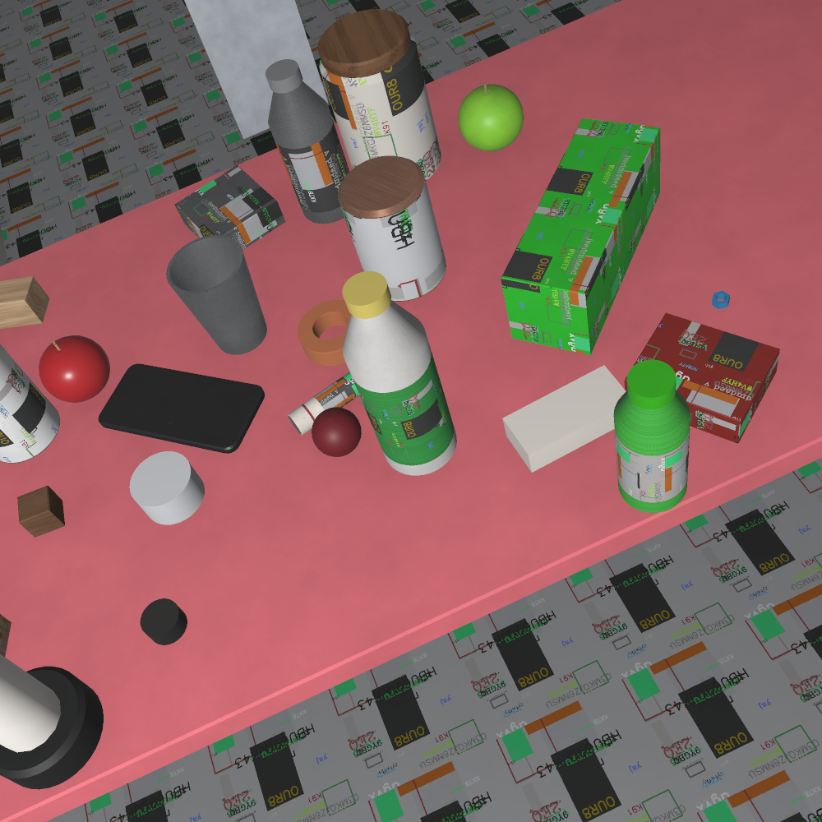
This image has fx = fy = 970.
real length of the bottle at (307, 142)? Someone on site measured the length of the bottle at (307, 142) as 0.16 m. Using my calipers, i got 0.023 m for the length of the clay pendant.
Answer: 0.16 m
